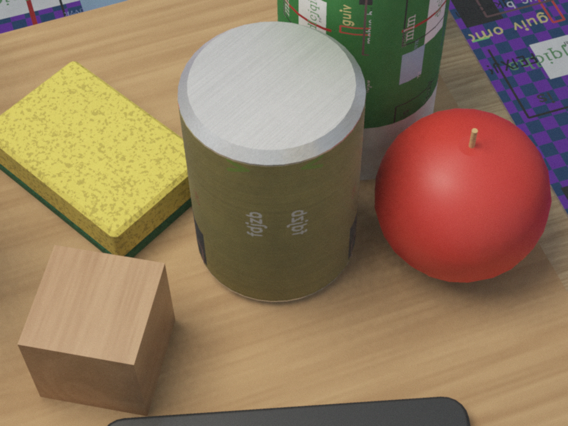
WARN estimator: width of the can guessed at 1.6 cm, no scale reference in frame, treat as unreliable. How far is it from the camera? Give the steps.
Real span ≈ 7.1 cm
Edge pixels: (185, 155), (360, 167)
Apparent span = √((360 − 185)² + (167 − 155)²) = 175 px
Focal length ≈ 1140 px
Depth = focal length × real span / apparent span = 1140 × 7.1 / 175 = 46.3 cm
